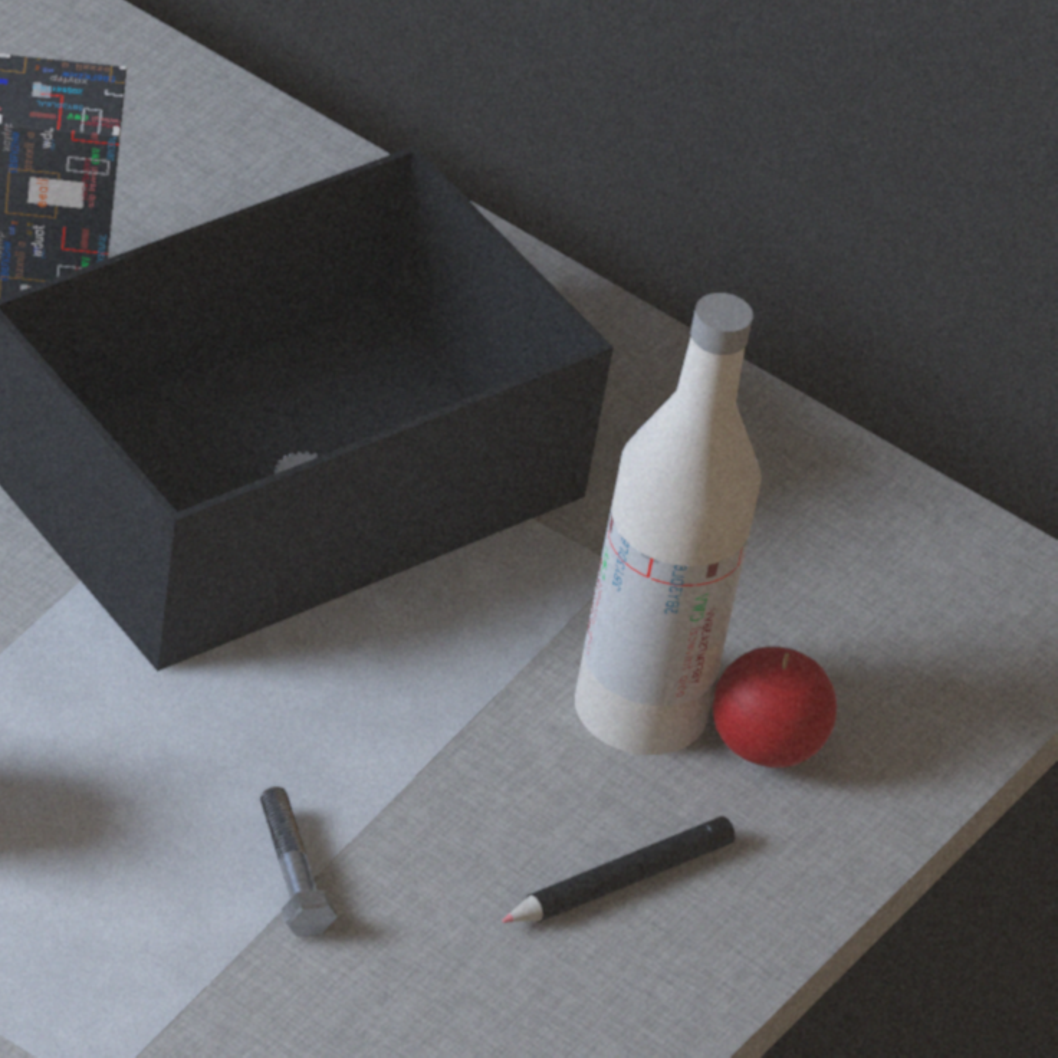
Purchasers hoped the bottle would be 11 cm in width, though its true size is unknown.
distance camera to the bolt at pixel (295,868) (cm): 283
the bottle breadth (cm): 7
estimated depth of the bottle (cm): 283
